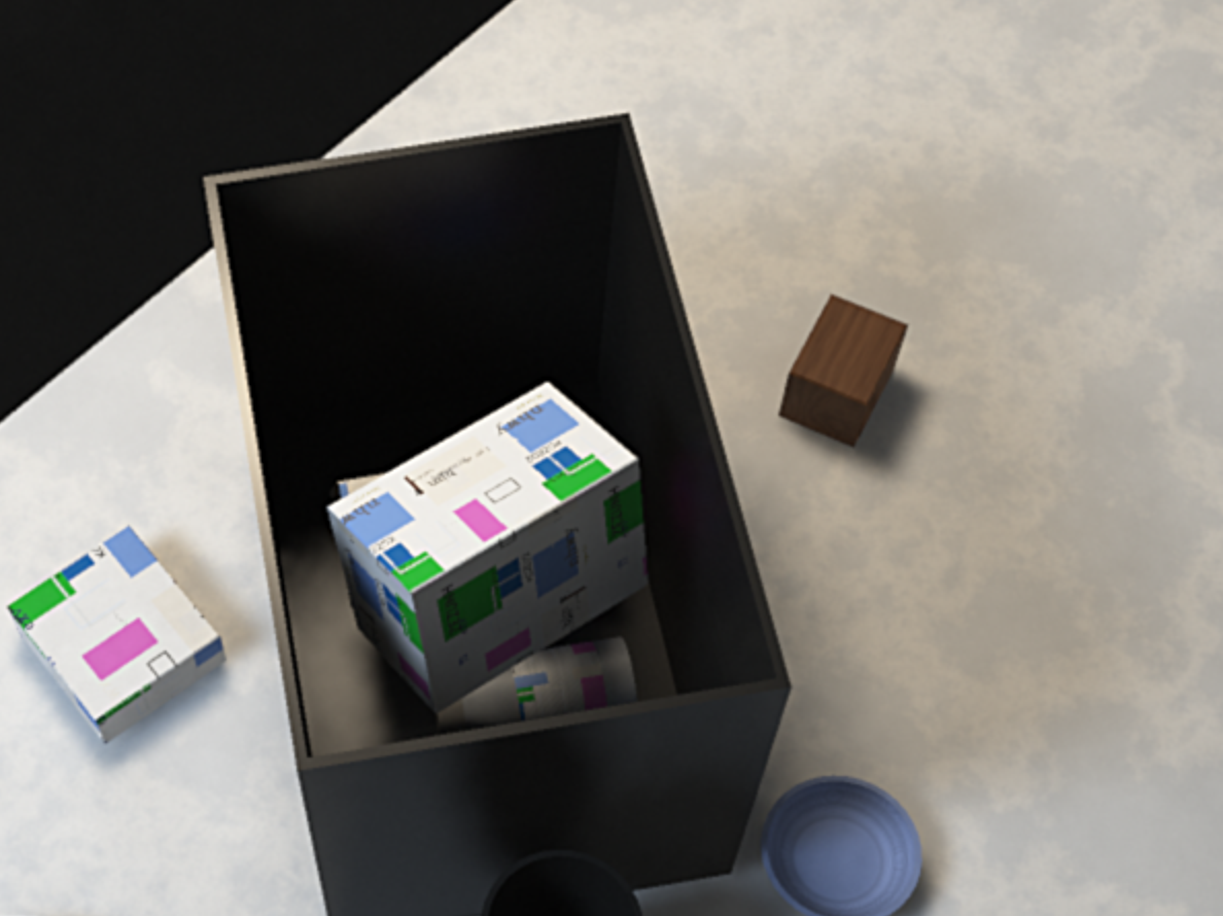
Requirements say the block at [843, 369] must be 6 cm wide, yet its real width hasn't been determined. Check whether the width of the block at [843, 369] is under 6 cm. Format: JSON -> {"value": true}
